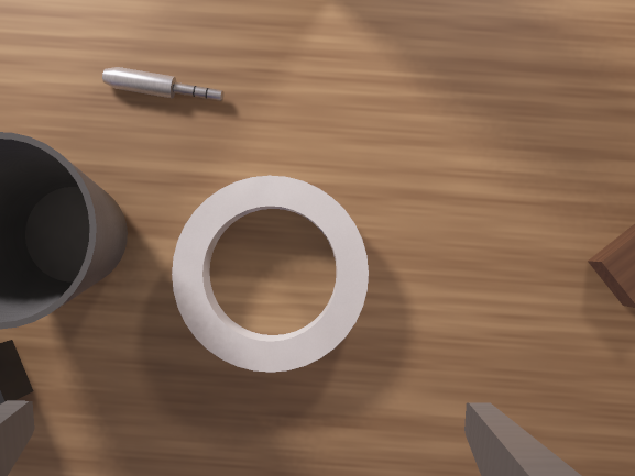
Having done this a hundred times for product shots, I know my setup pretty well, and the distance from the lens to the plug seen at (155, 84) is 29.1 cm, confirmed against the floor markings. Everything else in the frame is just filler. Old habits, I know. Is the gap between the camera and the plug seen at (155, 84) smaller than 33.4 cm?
yes
